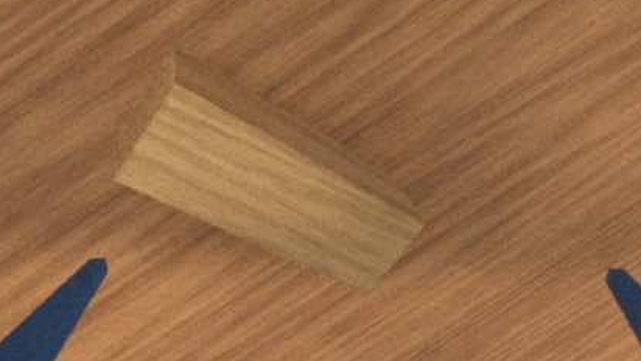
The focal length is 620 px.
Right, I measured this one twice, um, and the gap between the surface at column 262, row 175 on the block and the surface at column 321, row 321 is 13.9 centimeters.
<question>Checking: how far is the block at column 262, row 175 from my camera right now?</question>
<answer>approx. 23.9 centimeters</answer>
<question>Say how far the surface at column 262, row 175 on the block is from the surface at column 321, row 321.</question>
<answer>13.9 centimeters</answer>
